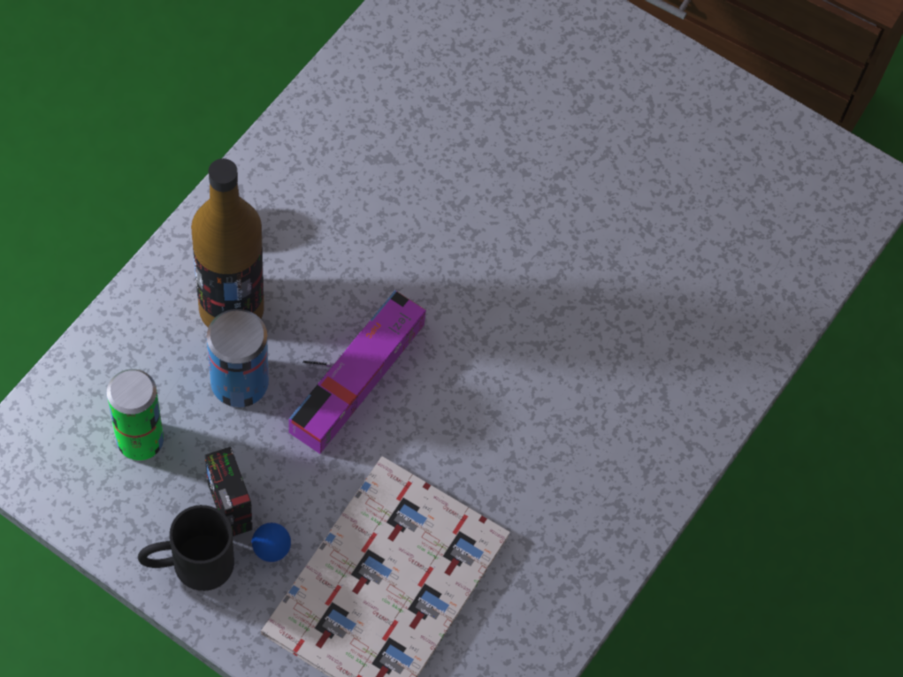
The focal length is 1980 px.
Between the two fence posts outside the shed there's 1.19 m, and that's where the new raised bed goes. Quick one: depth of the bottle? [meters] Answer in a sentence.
I'd estimate 2.1 m.
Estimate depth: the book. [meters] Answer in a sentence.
The camera is 2.14 m from the book.
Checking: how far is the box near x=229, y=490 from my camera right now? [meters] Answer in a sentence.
It's about 2.11 m away.
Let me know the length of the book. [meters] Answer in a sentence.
It's 0.24 m long.
